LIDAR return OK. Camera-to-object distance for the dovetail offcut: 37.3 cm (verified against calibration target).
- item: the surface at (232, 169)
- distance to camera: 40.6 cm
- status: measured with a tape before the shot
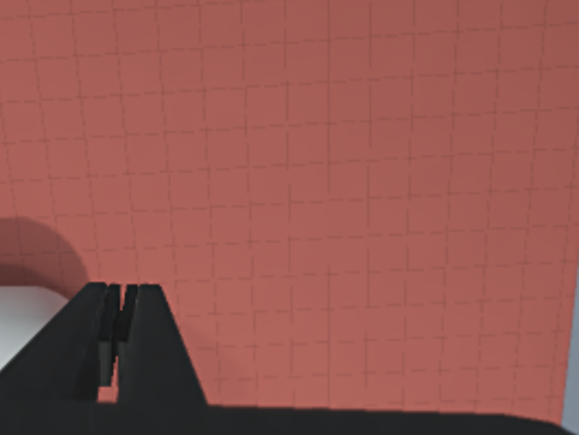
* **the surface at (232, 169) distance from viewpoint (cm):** 40.6
